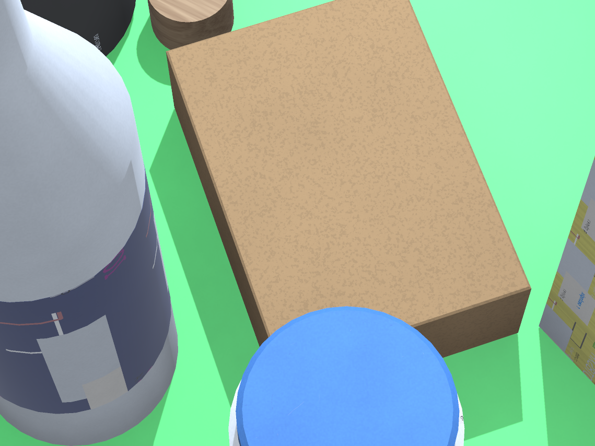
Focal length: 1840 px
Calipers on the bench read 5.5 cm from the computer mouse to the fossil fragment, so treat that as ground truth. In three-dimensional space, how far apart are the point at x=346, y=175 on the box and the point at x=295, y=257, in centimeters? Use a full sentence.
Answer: A straight line from the point at x=346, y=175 on the box to the point at x=295, y=257 would be 3.7 cm long.
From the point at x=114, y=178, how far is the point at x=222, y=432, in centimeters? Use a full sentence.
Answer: As the crow flies, the point at x=114, y=178 to the point at x=222, y=432 is 19.1 cm.
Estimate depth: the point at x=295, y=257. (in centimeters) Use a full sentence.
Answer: The distance between the lens and the point at x=295, y=257 is 66 cm.
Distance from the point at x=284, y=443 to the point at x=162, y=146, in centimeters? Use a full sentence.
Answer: Measured in 3D, the distance from the point at x=162, y=146 to the point at x=284, y=443 is 21.3 cm.
